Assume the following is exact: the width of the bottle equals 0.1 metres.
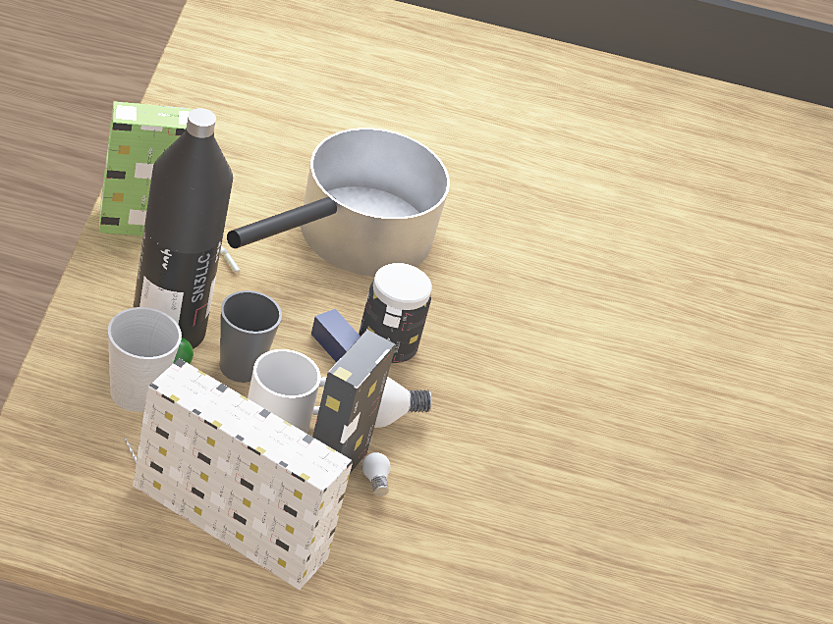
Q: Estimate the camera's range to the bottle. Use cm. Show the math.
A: Physical span ≈ 10.0 cm, as given
Opposite edges: (145, 219), (223, 233)
Apparent span = √((223 − 145)² + (233 − 219)²) = 79 px
Focal length ≈ 2130 px
Depth = focal length × physical span / apparent span = 2130 × 10.0 / 79 = 269.6 cm
